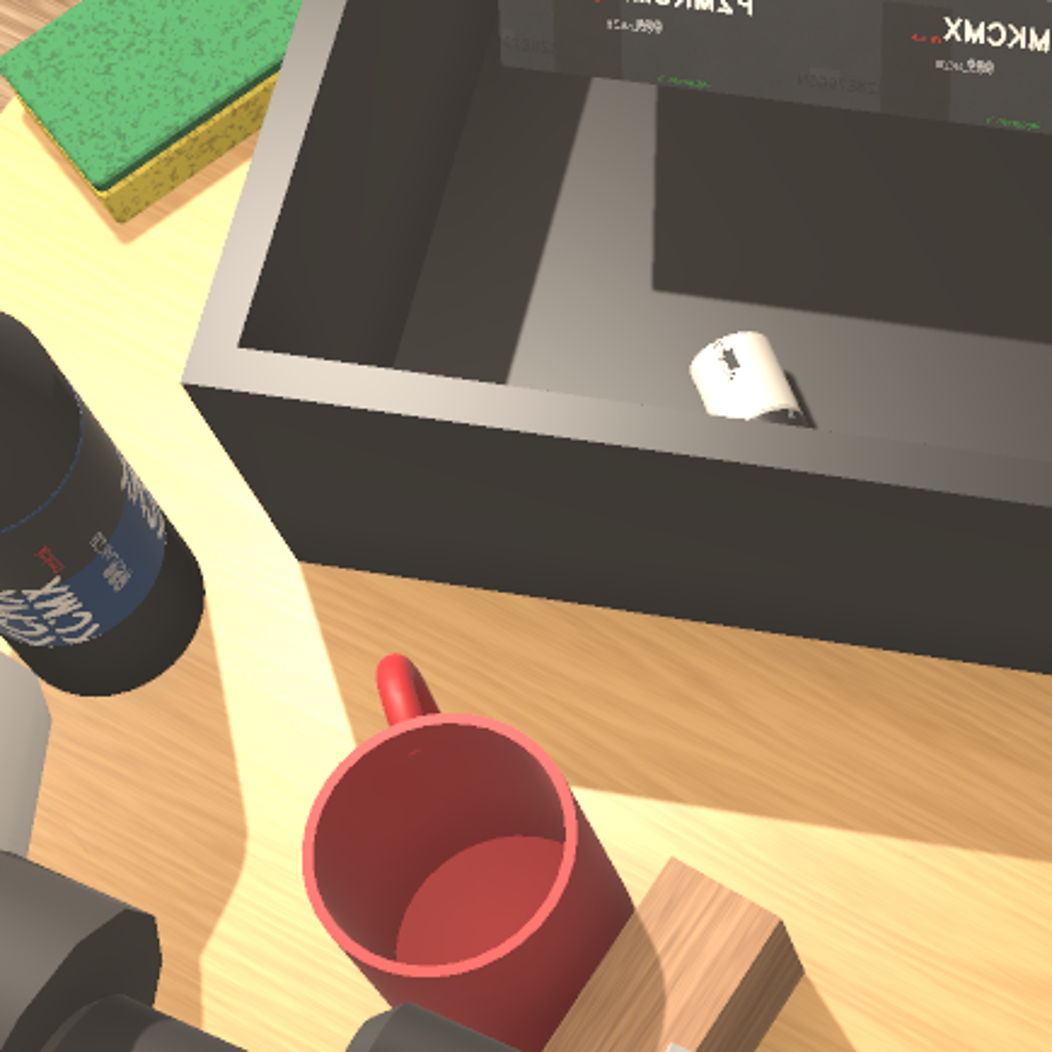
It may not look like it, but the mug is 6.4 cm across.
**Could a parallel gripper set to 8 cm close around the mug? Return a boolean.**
True

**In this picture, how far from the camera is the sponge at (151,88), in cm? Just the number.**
76.7

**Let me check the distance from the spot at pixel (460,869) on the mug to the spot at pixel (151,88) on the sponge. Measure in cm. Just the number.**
20.3

